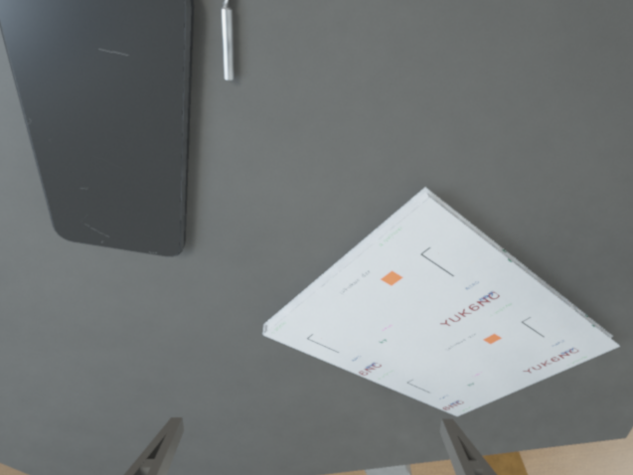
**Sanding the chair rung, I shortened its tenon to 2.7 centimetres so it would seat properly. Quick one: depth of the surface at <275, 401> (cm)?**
~38.1 centimetres

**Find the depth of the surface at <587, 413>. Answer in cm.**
~41.4 centimetres

